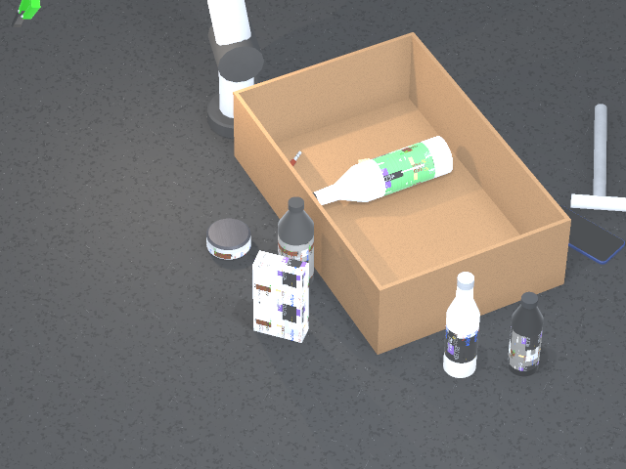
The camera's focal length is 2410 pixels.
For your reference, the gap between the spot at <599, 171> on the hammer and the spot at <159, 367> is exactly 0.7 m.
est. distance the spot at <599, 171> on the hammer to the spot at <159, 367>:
0.7 m
